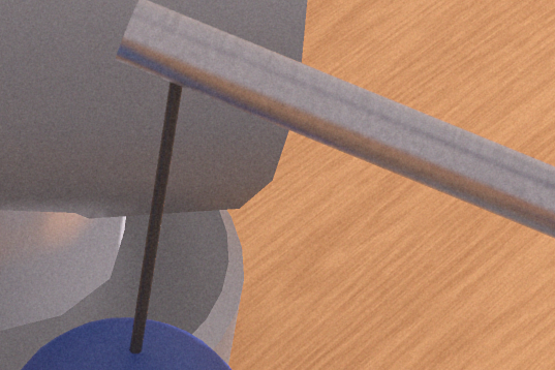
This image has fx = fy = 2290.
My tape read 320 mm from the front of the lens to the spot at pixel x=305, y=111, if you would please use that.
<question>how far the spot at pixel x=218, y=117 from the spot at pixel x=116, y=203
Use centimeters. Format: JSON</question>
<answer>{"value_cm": 3.3}</answer>
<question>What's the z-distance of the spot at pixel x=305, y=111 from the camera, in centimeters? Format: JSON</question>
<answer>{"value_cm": 32}</answer>
